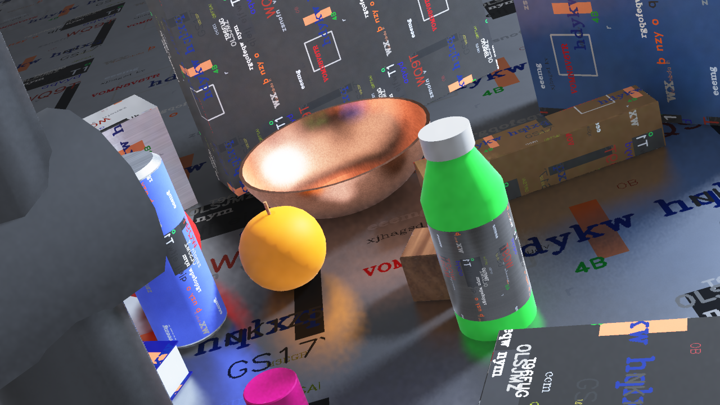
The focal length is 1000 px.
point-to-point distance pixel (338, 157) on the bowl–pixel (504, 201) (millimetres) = 326
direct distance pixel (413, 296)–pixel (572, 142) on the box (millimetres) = 176
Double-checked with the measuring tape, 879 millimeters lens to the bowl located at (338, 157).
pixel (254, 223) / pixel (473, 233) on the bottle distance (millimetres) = 198
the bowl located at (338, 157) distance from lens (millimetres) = 879
